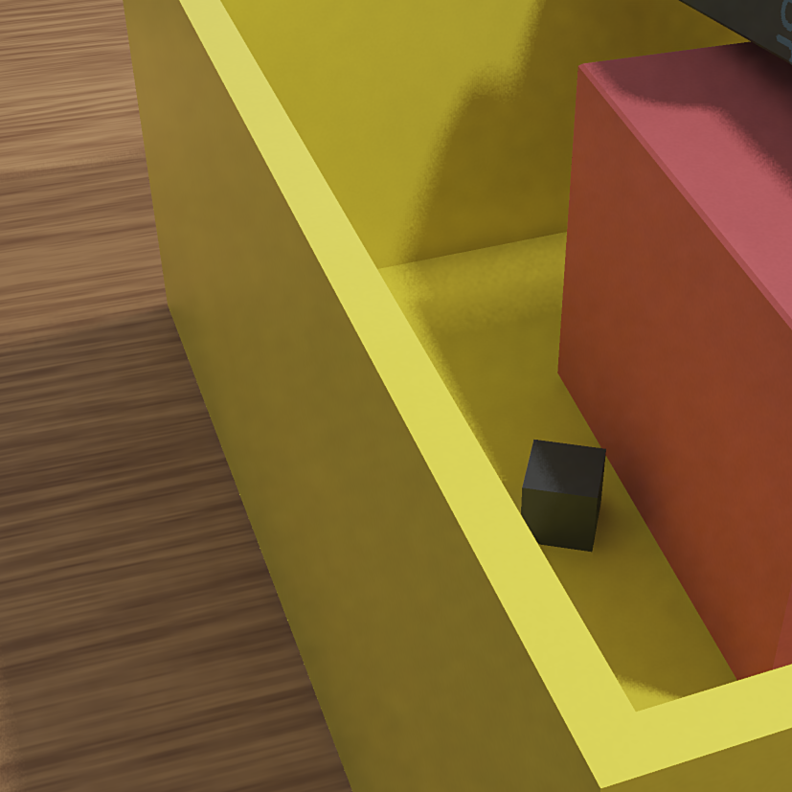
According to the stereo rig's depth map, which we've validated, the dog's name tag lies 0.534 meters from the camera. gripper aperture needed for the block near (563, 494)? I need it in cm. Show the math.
Distance from the camera ≈ 31.3 cm
Endpoints: (521, 490), (600, 500)
Size in the image = sqrt((600 - 521)^2 + (500 - 490)^2) = 80 px
Focal length ≈ 1460 px
Actual size = distance from the camera * size in the image / focal length = 31.3 * 80 / 1460 = 1.7 cm
